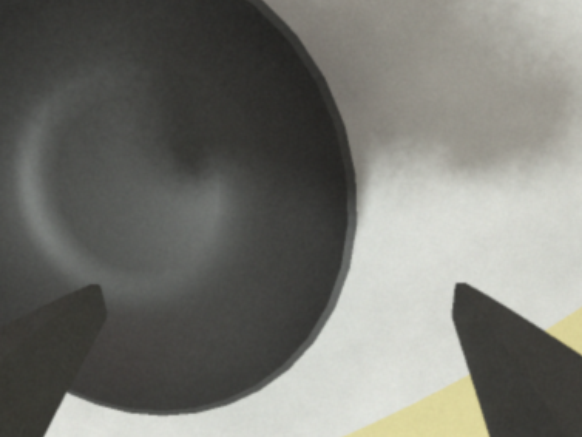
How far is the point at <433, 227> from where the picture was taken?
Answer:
188 mm
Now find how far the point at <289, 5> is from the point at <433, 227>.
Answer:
107 mm
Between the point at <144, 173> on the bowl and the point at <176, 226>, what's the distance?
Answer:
26 mm
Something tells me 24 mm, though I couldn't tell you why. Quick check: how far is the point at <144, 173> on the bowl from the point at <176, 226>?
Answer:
26 mm
